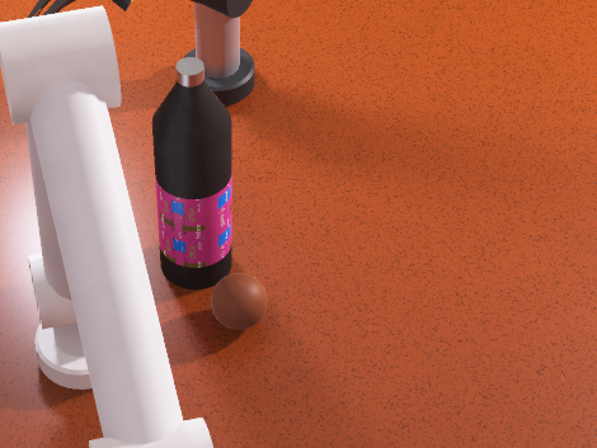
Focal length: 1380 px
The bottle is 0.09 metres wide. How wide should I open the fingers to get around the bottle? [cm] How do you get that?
Physical span = 9.0 cm (your figure)
Answer: 9.0 cm
